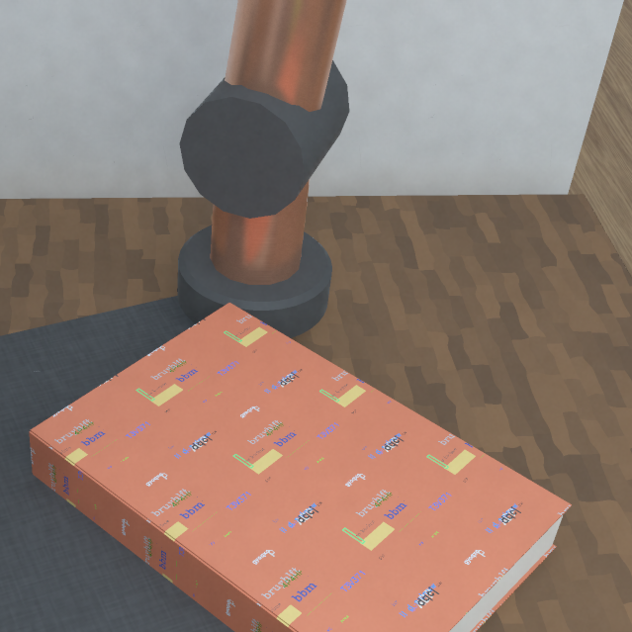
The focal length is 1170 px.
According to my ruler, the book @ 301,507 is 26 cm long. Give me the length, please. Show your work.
Real size = 26.0 cm (as stated)
There's nothing to calculate: the length is 26.0 cm.
